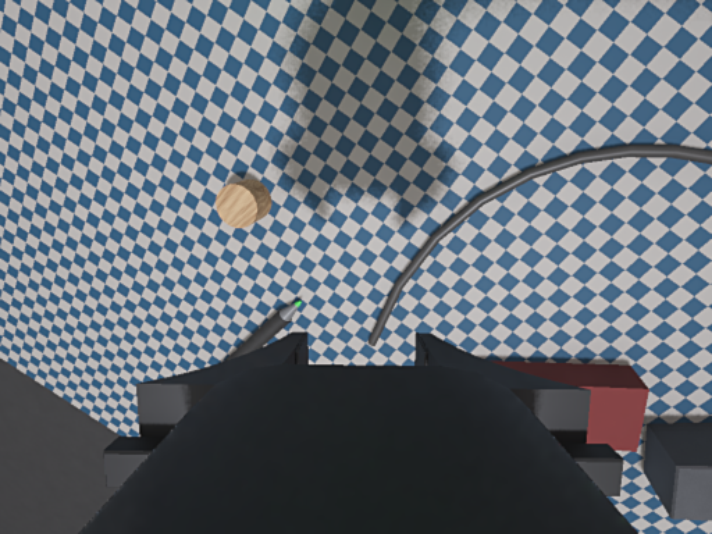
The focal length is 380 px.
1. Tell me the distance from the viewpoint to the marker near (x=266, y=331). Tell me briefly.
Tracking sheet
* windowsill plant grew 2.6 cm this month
Maybe 29 cm.
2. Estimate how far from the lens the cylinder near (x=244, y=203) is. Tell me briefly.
Its depth is about 24 cm.
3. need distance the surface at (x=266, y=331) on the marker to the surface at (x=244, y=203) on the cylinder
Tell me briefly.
Roughly 10 cm.
